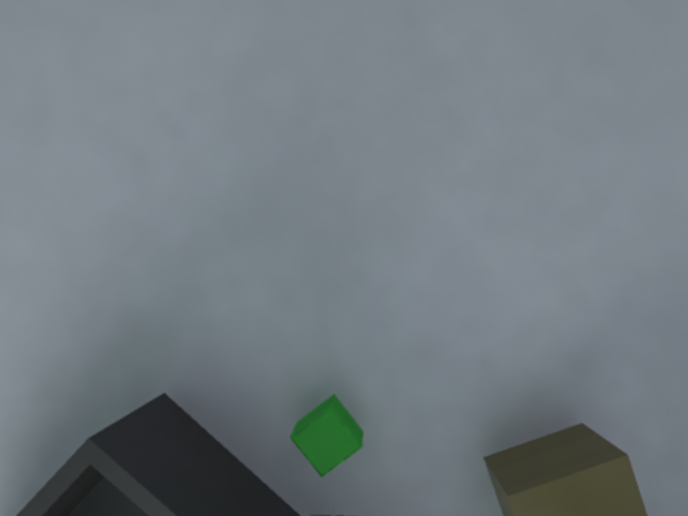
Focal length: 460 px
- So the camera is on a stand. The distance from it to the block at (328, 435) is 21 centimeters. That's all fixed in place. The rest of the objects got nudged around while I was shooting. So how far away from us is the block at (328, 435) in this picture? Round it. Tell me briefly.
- From what you told me, 21 centimeters.
